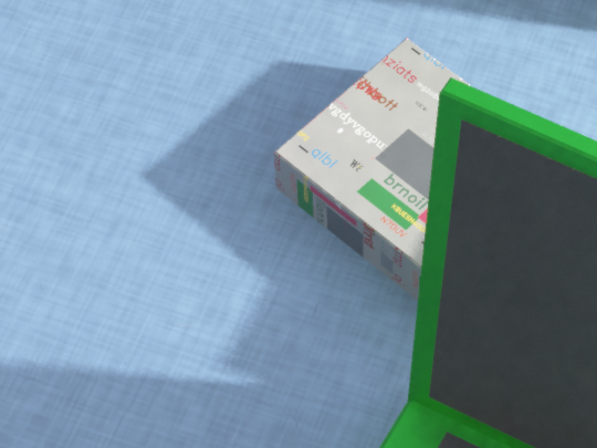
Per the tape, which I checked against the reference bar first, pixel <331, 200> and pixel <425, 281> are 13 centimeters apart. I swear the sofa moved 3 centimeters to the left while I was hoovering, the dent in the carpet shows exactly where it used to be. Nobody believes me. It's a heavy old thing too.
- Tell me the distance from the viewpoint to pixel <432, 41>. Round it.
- 119 centimeters
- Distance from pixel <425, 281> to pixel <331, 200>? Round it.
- 13 centimeters
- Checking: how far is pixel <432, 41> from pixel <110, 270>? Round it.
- 21 centimeters
